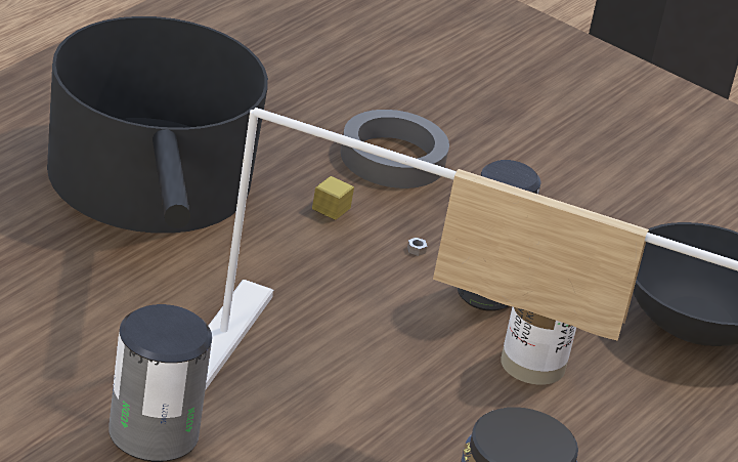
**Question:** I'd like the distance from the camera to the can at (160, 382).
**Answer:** 185 cm.

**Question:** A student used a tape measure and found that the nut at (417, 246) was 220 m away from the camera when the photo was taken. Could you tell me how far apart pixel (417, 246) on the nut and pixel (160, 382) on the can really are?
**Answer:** 42 cm.

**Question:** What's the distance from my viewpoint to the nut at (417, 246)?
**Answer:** That 220 m doesn't fit this picture. I'd estimate 220 cm.

